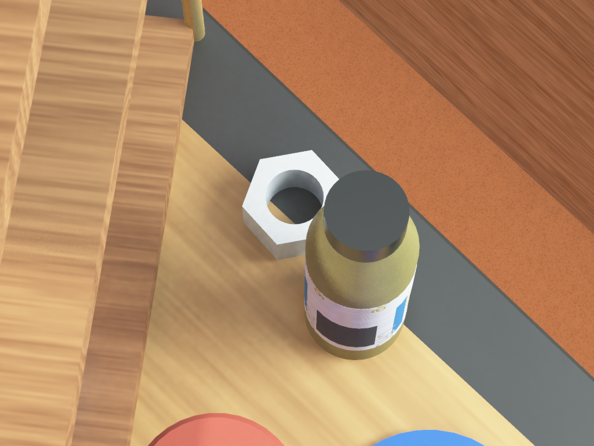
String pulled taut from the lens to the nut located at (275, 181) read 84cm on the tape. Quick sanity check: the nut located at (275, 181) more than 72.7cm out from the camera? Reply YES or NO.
YES

